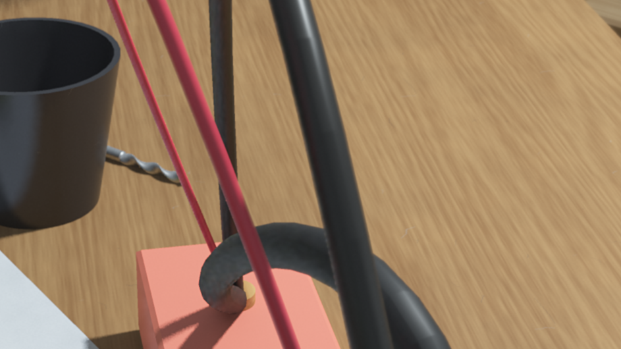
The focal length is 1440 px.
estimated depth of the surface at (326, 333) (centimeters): 55
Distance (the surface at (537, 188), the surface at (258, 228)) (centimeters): 41
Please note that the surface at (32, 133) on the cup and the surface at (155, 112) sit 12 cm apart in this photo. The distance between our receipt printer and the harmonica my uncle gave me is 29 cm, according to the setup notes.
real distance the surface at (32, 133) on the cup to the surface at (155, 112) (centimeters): 12
